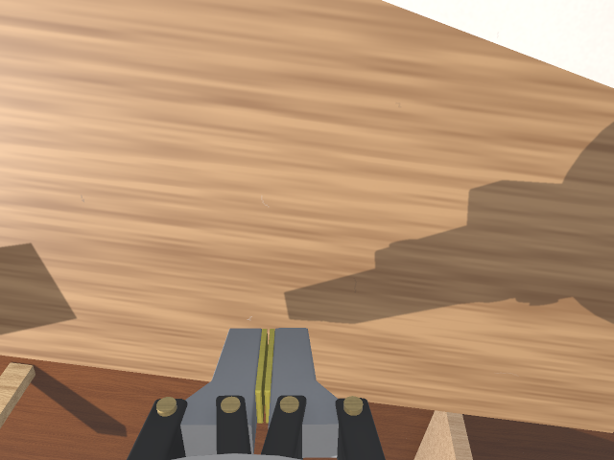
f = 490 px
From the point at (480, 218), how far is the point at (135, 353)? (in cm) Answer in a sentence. It's about 12.2 cm.
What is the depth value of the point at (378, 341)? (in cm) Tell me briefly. Maybe 15.9 cm.
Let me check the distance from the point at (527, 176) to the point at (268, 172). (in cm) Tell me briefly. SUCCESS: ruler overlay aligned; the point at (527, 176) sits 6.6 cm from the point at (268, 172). Straight line: 6.6 cm.
